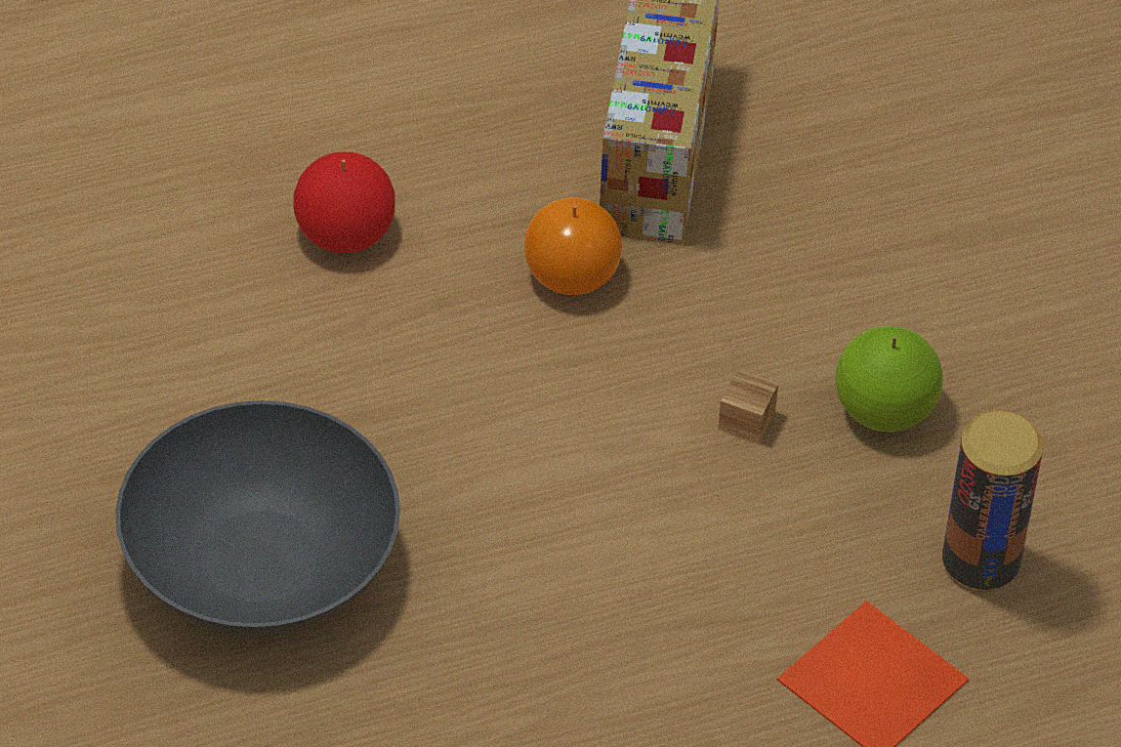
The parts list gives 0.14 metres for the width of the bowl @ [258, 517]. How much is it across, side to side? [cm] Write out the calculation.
True span = 14.0 cm (as stated)
There's nothing to calculate: the width is 14.0 cm.
